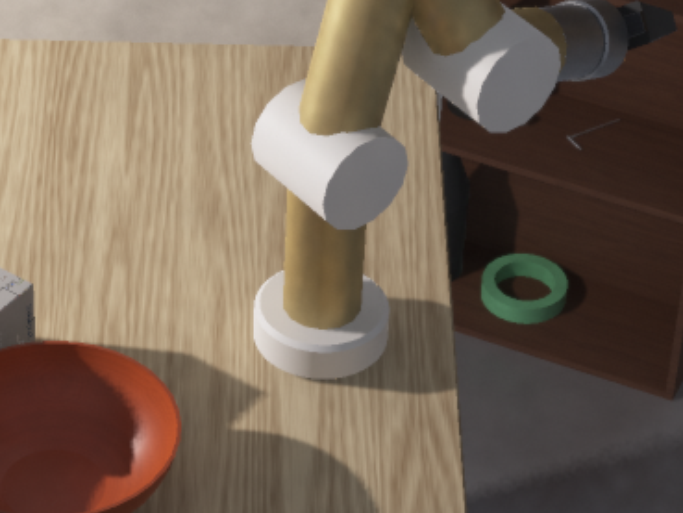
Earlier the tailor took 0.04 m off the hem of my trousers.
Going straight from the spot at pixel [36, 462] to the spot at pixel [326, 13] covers 0.39 m.
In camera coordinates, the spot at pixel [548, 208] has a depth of 3.62 m.
